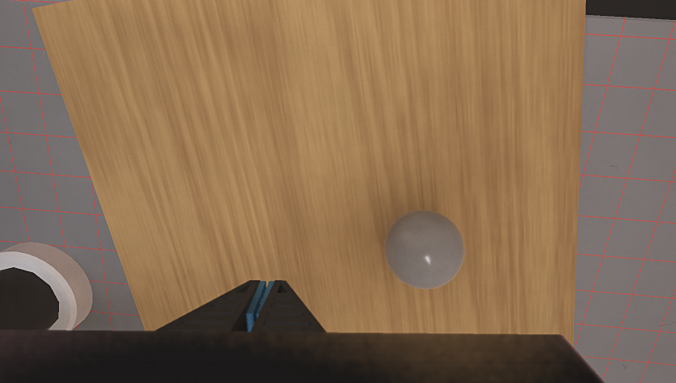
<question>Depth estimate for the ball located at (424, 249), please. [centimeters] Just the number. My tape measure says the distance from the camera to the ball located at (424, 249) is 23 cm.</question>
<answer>23</answer>
